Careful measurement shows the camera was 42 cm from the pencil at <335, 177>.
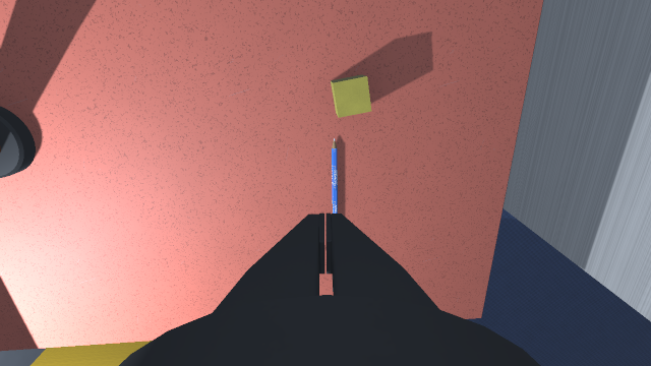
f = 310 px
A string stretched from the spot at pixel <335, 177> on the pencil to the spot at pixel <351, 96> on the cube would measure 11.6 cm.
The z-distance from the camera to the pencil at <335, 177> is 42 cm.
